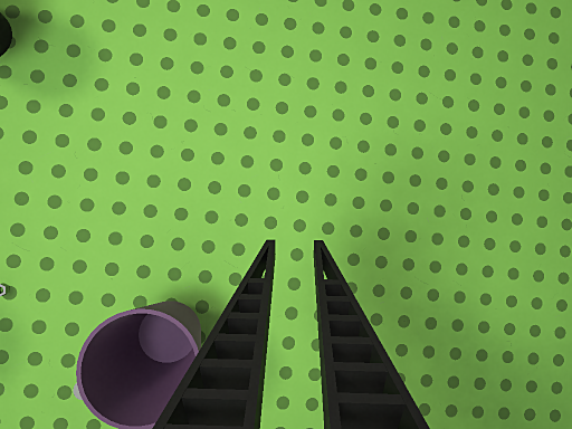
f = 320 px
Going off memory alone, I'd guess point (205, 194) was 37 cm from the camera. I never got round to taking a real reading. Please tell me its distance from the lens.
30 cm

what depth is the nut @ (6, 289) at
28 cm

